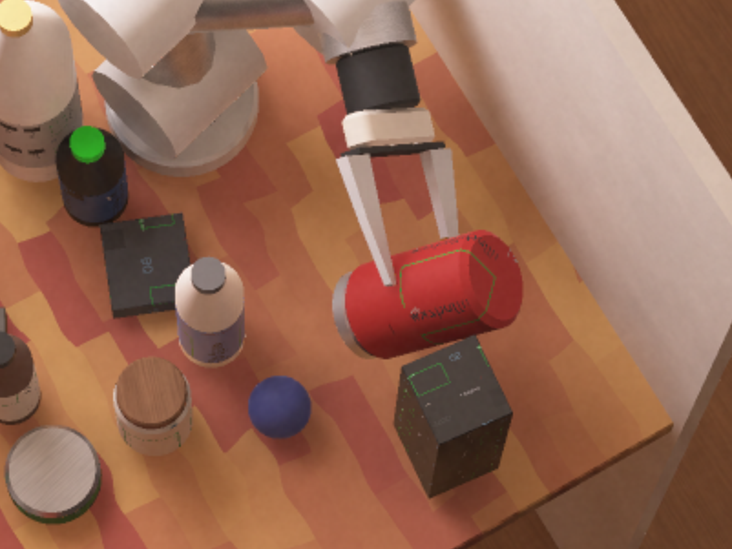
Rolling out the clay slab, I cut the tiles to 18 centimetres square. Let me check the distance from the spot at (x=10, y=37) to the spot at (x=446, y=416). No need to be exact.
The distance from the spot at (x=10, y=37) to the spot at (x=446, y=416) is 49 centimetres.
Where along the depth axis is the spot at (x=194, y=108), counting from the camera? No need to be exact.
In camera coordinates, the spot at (x=194, y=108) has a depth of 301 centimetres.
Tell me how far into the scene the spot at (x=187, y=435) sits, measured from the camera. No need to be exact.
The spot at (x=187, y=435) has a depth from the camera of 303 centimetres.
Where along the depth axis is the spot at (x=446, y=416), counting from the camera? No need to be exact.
The spot at (x=446, y=416) has a depth from the camera of 286 centimetres.
